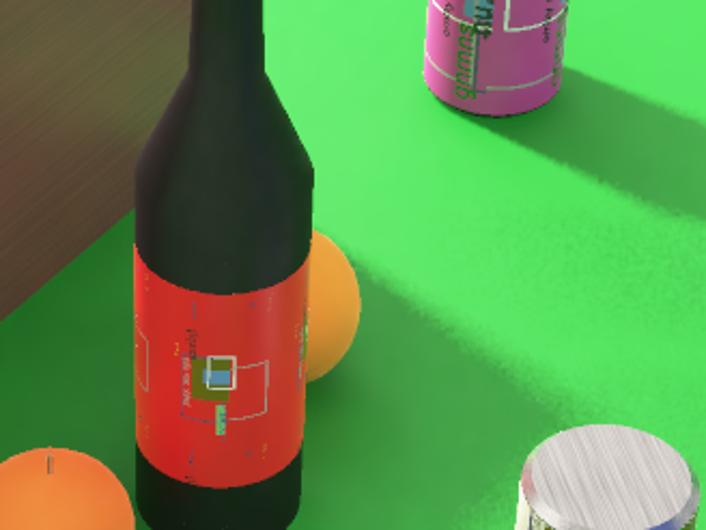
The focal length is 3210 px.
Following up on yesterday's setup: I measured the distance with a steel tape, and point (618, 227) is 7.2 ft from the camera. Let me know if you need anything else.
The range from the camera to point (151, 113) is 7.1 ft.
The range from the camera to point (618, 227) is 7.2 ft.
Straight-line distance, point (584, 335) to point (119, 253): 1 ft.
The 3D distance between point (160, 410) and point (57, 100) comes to 0.9 ft.
